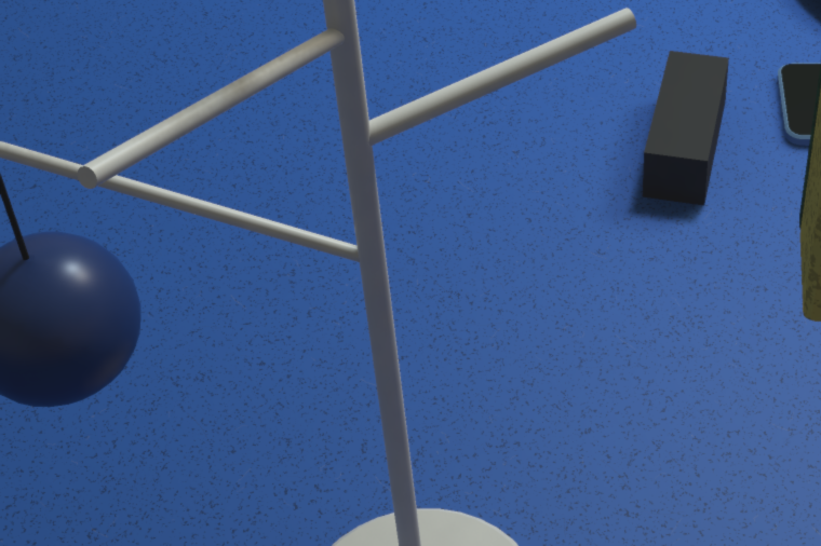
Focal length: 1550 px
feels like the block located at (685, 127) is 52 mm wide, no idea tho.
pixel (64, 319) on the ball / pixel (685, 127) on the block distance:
444 mm
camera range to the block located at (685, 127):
920 mm
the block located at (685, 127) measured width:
40 mm
